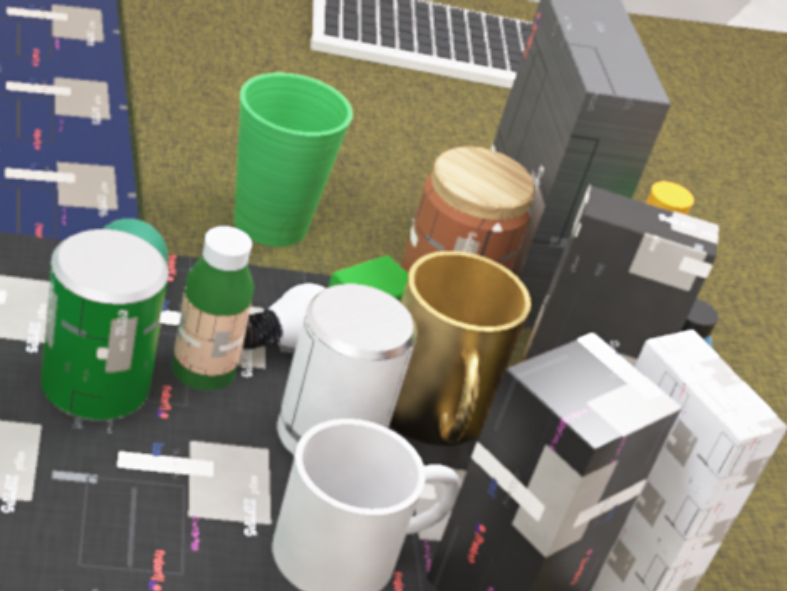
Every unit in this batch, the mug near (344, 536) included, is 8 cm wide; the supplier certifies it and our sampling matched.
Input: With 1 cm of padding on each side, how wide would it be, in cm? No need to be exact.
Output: 10 cm
